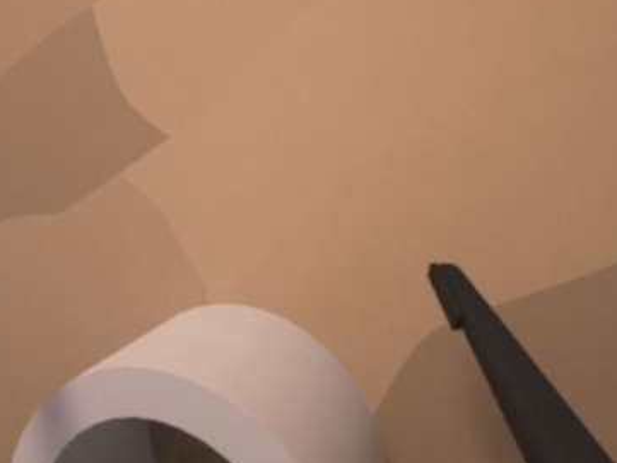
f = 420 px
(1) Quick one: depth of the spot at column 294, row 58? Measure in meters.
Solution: ~0.132 meters
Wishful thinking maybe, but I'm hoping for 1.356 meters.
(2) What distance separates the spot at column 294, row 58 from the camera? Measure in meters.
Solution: ~0.132 meters
